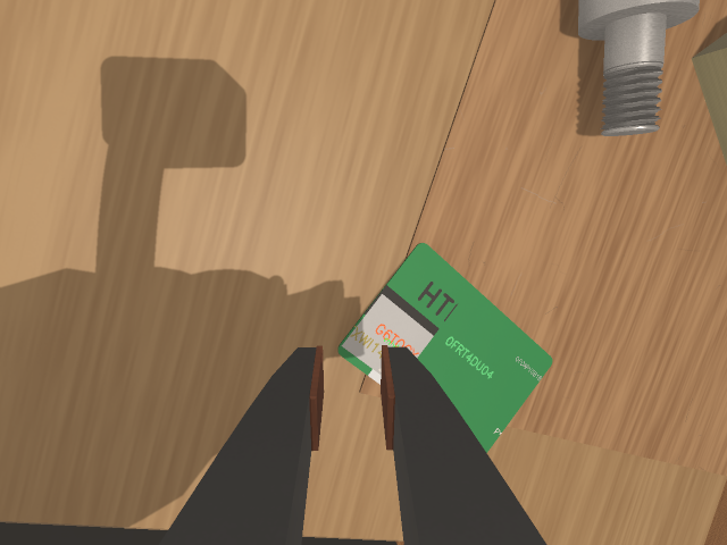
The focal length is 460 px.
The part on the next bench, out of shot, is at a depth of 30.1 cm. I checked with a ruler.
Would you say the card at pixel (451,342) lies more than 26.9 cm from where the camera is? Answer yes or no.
no

